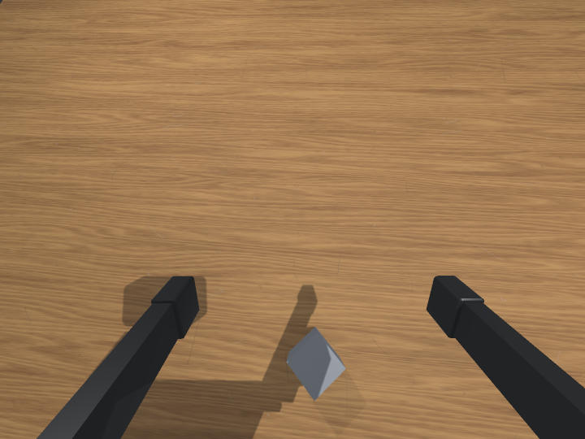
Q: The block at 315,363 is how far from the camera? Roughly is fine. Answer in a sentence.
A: I'd estimate 17 centimeters.
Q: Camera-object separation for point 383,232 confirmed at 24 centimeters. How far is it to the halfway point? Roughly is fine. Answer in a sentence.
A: It works out to 12 centimeters.
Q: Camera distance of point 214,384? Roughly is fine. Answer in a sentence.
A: It's 20 centimeters away.
